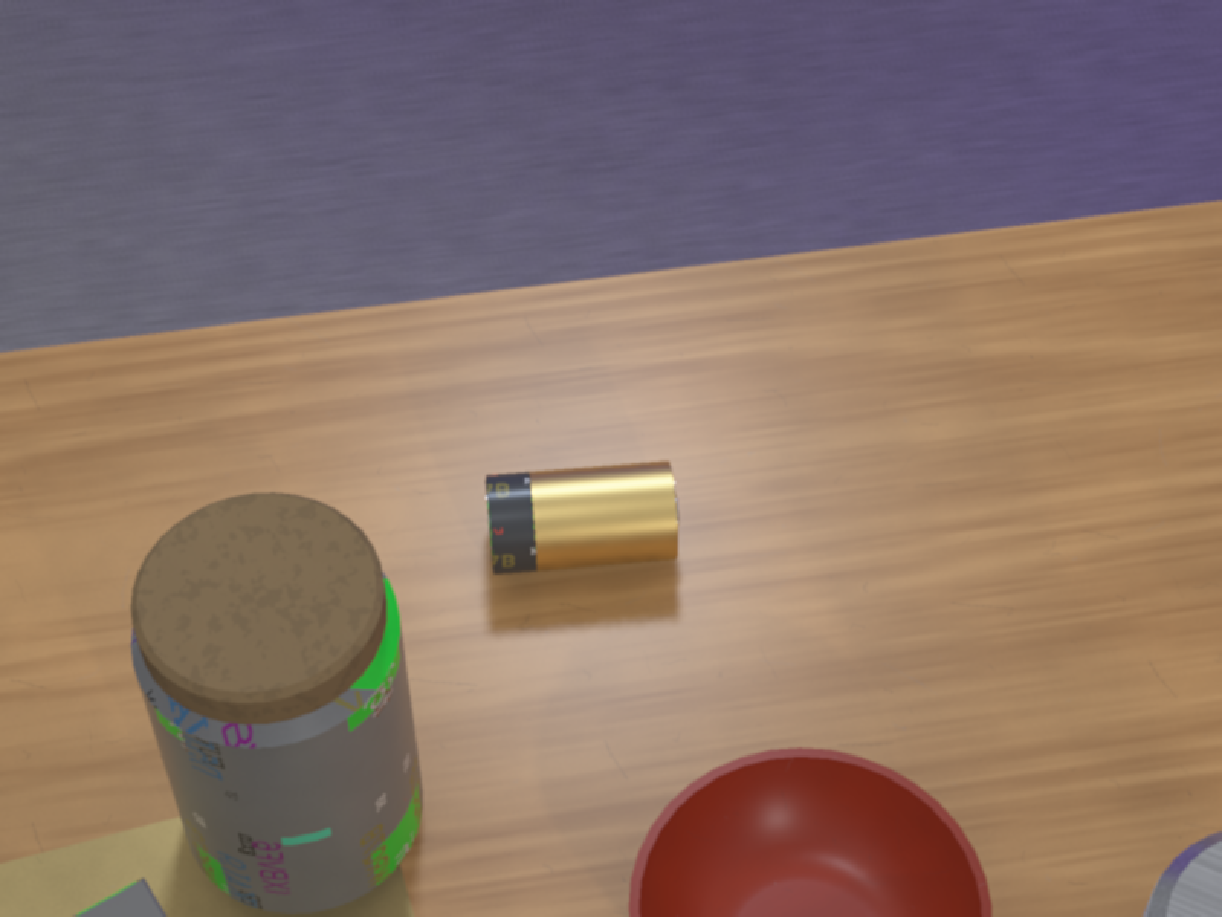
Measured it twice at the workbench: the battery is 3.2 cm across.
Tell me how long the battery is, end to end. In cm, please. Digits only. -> 6.1
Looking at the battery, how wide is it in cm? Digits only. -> 3.2
